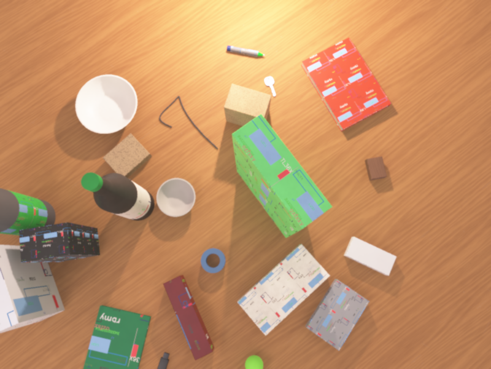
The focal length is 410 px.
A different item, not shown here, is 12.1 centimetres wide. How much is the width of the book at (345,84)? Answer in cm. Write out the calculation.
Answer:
Depth ~ 100.1 cm
Edges: (321, 98), (368, 69)
Size in the image = sqrt((368 - 321)**2 + (98 - 69)**2) = 55 px
Actual size = depth * size in the image / focal length = 100.1 * 55 / 410 = 13.4 cm
